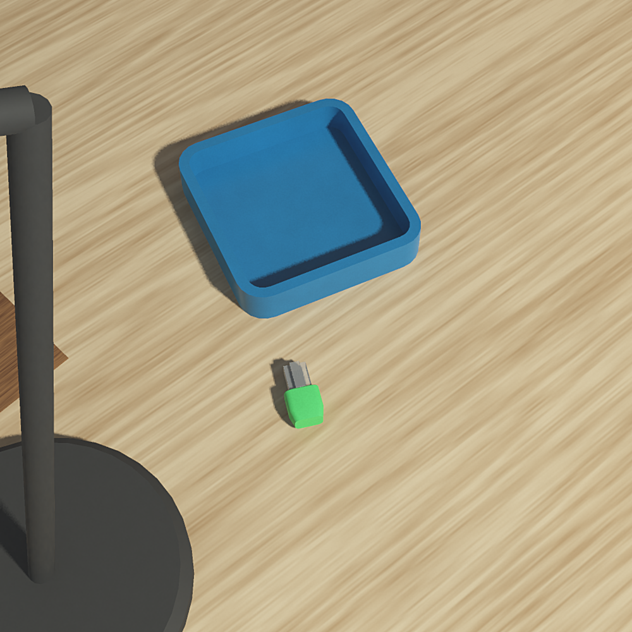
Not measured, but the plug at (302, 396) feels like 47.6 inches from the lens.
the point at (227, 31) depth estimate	29 inches
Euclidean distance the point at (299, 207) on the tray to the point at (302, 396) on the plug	4.9 inches
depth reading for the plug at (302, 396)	23.3 inches
